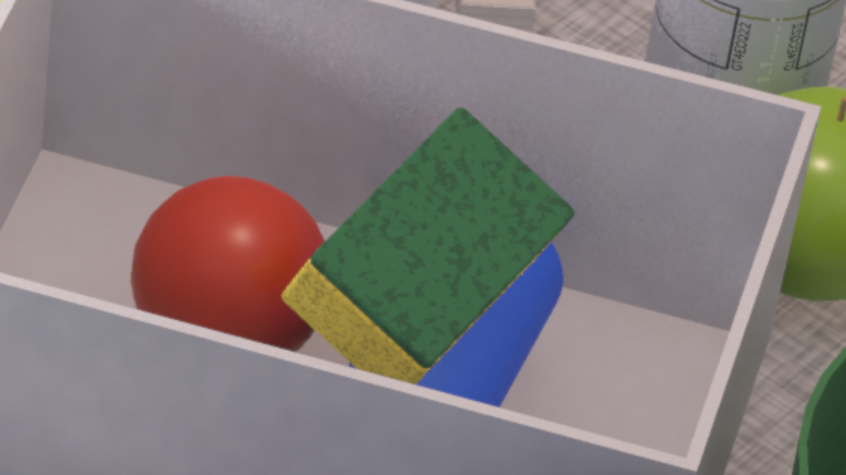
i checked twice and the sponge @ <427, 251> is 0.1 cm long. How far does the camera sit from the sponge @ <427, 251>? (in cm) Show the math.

0.1 cm can't be right, so I'll go by the picture.
Actual span: about 9.7 cm
Edge pixels: (335, 349), (517, 158)
Span in the image = sqrt((517 - 335)^2 + (349 - 158)^2) = 264 px
Focal length: about 4870 px
Distance = focal length * actual span / span in the image = 4870 * 9.7 / 264 = 178.9 cm
